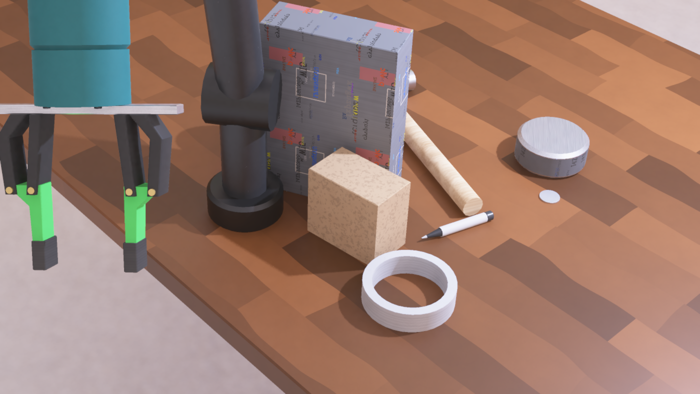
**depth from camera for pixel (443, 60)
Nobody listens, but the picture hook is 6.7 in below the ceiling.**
The distance from the camera to pixel (443, 60) is 56.7 in.

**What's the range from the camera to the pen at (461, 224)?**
The distance between the lens and the pen at (461, 224) is 45.2 in.

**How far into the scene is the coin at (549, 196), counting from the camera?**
The z-distance from the camera to the coin at (549, 196) is 47.4 in.

